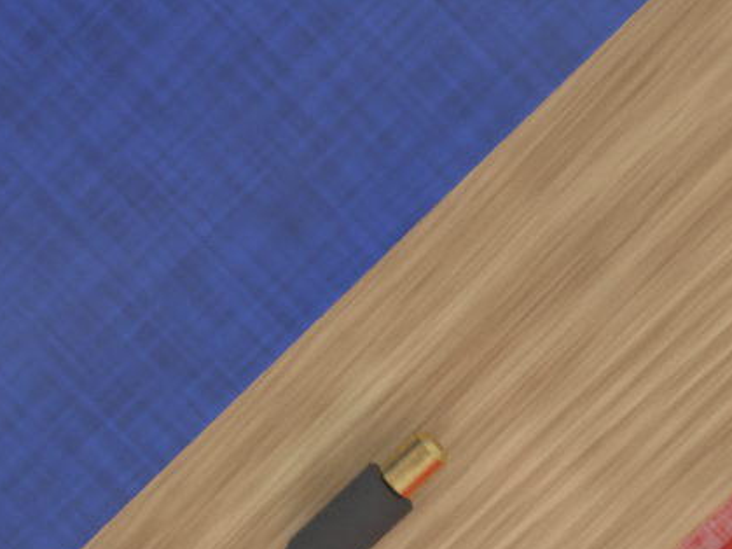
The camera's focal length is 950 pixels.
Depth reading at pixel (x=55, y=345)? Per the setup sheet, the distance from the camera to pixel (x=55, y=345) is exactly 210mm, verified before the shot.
210mm

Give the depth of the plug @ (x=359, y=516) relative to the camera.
Approx. 194mm

